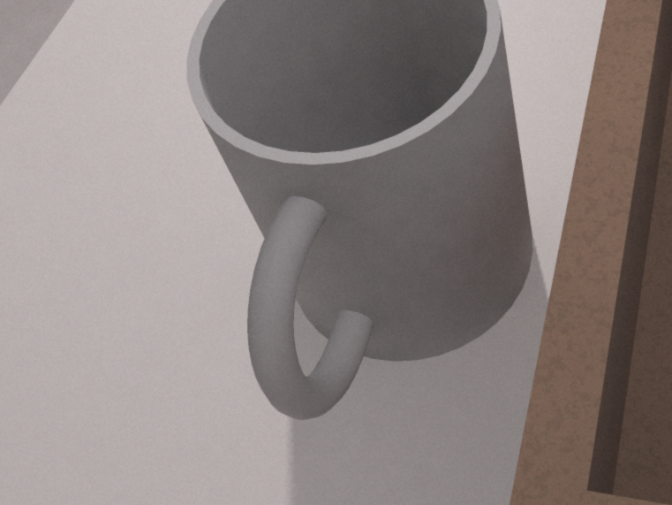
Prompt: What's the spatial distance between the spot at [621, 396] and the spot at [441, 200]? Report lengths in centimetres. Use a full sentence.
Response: The spot at [621, 396] and the spot at [441, 200] are 6.5 cm apart.

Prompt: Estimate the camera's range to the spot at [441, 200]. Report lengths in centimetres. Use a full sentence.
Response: The distance from the camera to the spot at [441, 200] is 23.6 cm.

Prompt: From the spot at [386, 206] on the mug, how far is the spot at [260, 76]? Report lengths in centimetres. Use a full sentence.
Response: From the spot at [386, 206] on the mug to the spot at [260, 76] it is 6.4 cm.

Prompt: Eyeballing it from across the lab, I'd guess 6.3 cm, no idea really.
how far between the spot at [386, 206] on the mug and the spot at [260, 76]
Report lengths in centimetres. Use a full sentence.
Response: The direct distance between the spot at [386, 206] on the mug and the spot at [260, 76] works out to 6.4 cm.

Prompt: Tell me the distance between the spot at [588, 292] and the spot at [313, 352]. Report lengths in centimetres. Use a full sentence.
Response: The direct distance between the spot at [588, 292] and the spot at [313, 352] works out to 11.2 cm.

